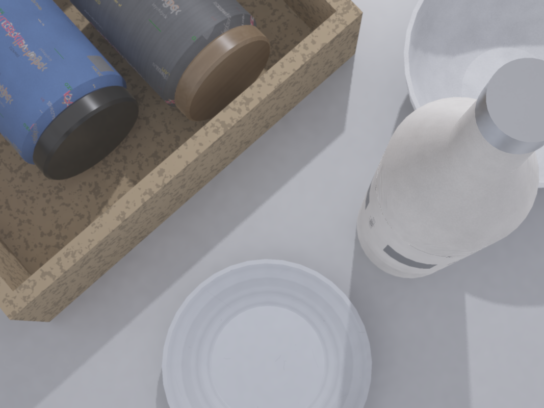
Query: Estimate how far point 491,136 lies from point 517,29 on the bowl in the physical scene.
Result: 13.3 inches
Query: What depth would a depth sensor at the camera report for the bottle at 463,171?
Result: 12.4 inches
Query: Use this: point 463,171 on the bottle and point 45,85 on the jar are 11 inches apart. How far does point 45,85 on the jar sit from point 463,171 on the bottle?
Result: 11 inches
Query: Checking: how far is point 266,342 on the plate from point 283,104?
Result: 6.5 inches
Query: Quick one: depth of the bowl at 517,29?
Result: 21.7 inches
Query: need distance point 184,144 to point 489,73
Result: 9.1 inches
